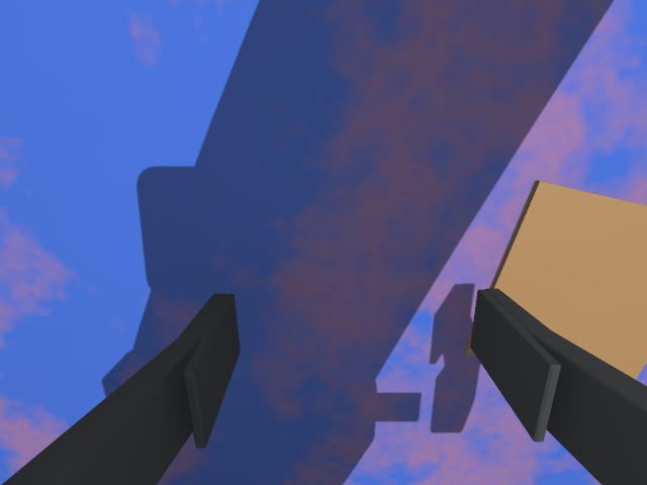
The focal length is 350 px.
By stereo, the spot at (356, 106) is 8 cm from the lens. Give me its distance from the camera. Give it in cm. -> 8 centimetres
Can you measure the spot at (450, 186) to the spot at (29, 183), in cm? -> 10.5 centimetres
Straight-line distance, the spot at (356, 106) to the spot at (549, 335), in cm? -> 6.1 centimetres
